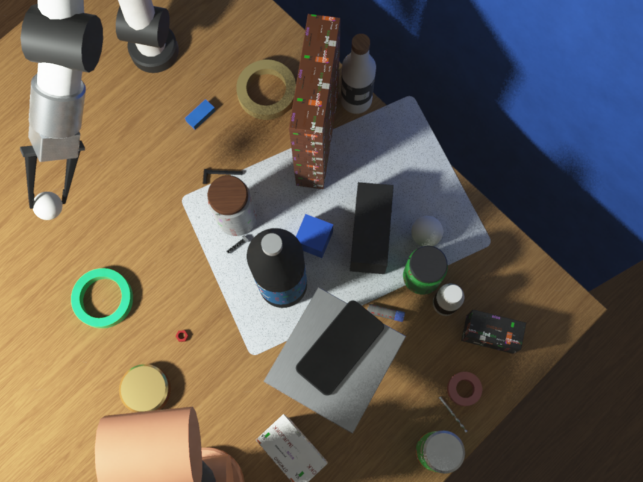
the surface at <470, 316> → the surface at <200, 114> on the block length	2.1 ft
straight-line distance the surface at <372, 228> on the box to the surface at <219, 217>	0.9 ft
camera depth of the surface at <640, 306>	7.1 ft
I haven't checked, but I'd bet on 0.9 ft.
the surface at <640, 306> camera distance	7.1 ft
